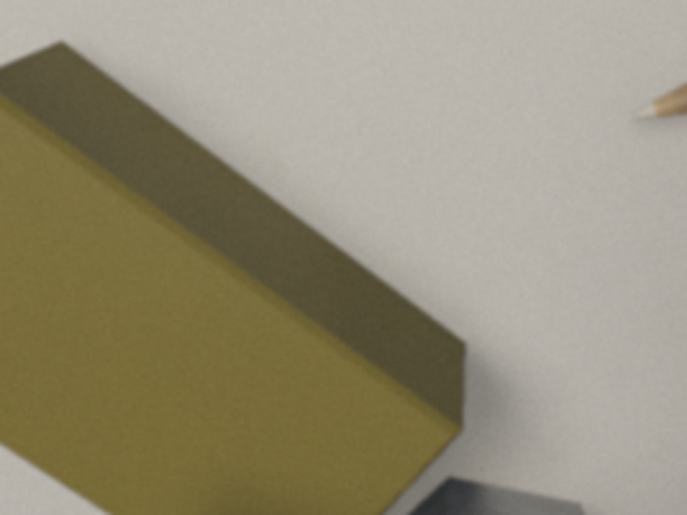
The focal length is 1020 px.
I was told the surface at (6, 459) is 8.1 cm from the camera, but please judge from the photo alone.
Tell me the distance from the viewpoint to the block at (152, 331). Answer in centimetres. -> About 13.1 cm from the camera.
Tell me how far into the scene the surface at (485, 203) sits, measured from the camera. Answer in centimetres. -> I'd estimate 14.9 cm.
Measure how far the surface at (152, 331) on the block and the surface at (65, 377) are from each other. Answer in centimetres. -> Approximately 1.4 cm.
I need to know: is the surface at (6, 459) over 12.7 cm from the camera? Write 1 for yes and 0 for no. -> 1
